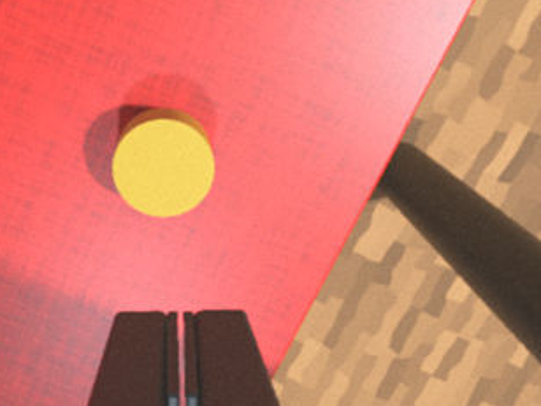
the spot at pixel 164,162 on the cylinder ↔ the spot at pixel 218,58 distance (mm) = 62
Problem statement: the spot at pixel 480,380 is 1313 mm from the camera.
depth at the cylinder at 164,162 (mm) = 339
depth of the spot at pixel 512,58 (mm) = 1118
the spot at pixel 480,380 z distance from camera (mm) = 1313
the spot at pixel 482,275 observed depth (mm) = 777
